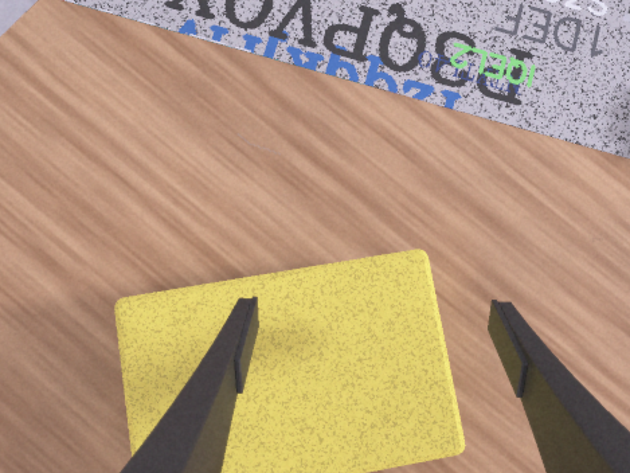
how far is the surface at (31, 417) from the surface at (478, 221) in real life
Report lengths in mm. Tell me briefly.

Looks like 173 mm.

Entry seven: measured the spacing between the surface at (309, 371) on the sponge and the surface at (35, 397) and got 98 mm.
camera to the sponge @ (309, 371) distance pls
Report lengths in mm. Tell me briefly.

That's 180 mm.

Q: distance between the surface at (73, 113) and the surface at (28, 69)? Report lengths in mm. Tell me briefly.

I get 24 mm.

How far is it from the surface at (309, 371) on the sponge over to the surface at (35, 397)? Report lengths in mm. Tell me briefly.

Using the given value, 98 mm.

